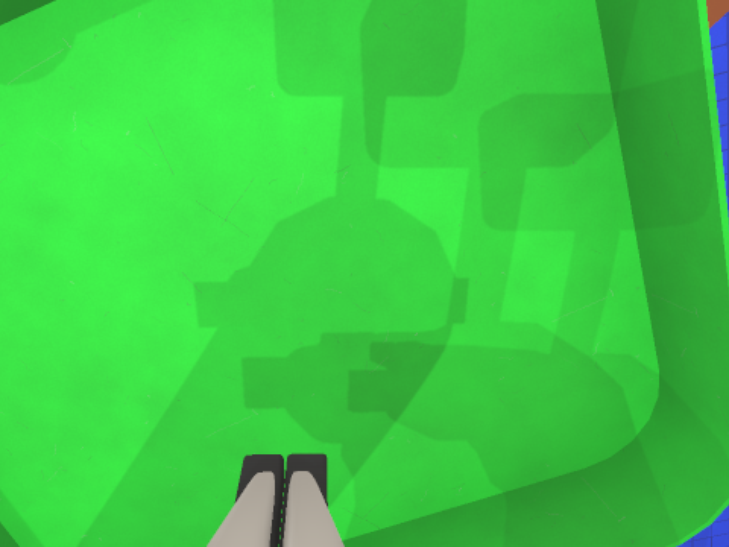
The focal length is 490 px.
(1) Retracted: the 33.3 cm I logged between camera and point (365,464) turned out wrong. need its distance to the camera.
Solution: ~22.9 cm
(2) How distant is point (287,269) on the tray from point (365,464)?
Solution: ~10.2 cm
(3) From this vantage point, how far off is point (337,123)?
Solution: ~17.7 cm
